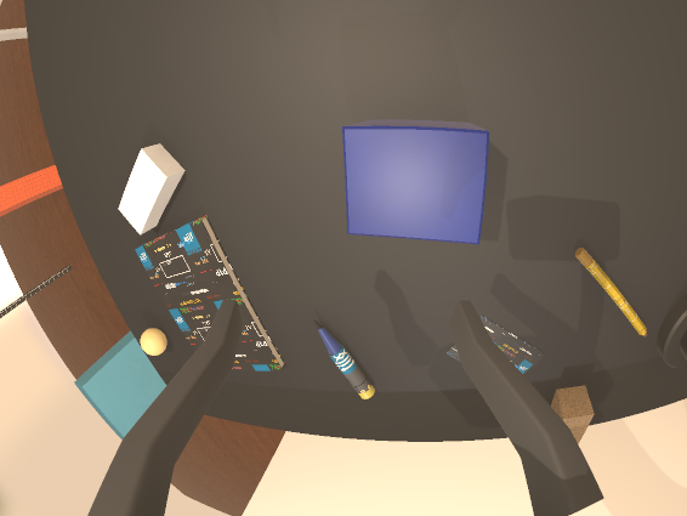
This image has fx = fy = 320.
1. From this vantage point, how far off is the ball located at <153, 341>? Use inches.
14.6 inches
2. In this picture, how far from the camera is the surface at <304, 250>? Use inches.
10.7 inches
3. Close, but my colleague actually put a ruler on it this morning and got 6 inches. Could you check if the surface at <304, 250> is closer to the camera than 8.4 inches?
Yes
